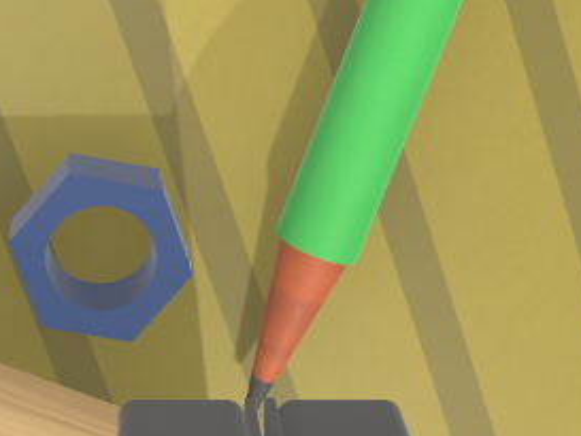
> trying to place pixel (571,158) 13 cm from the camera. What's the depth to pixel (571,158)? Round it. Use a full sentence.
The camera is separated from pixel (571,158) by 16 cm.
